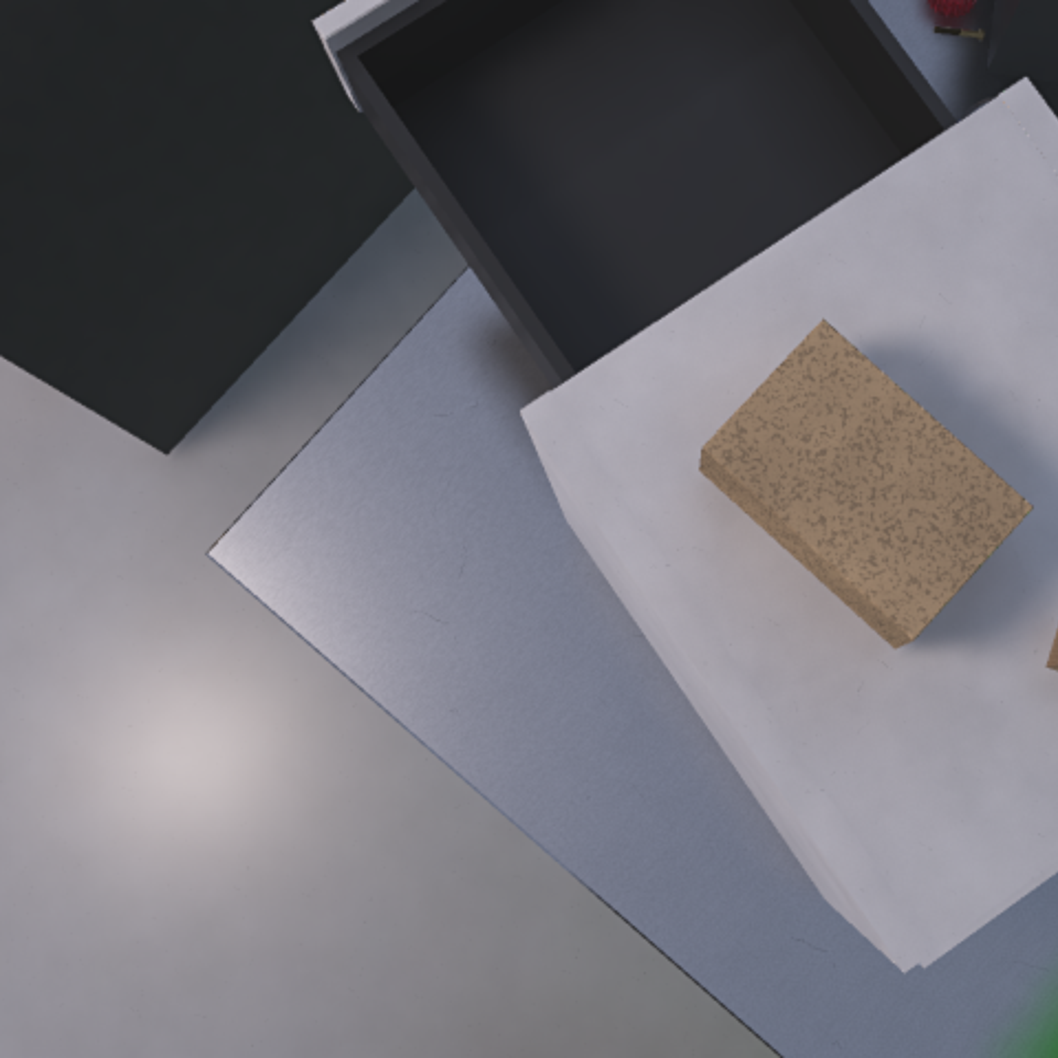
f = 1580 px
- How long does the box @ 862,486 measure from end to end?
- 123 millimetres.
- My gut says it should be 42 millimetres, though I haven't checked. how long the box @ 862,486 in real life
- 123 millimetres.
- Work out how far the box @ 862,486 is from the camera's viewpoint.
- 693 millimetres.
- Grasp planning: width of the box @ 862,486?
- 86 millimetres.
